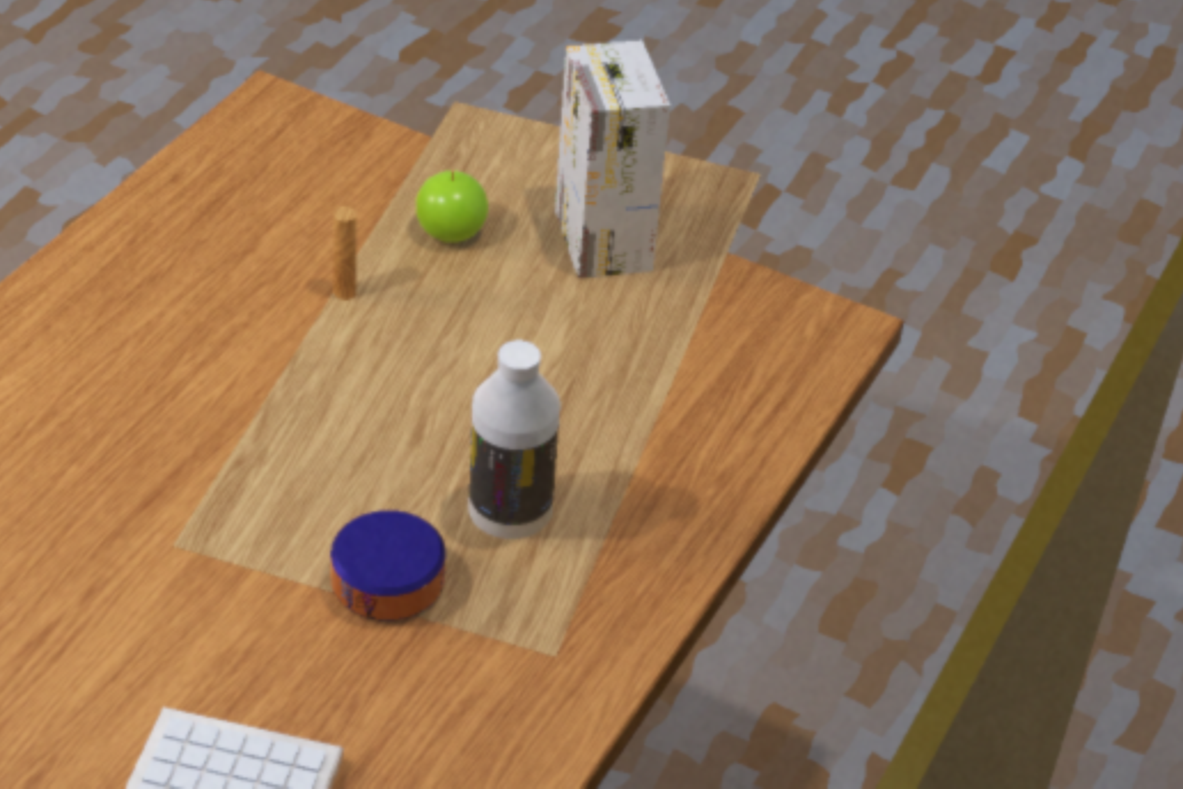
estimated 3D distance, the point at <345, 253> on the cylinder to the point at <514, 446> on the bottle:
0.31 metres
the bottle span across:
0.06 metres
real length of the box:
0.2 metres
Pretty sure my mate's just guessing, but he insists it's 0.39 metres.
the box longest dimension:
0.2 metres
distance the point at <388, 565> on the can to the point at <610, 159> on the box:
0.42 metres
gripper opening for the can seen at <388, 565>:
0.08 metres
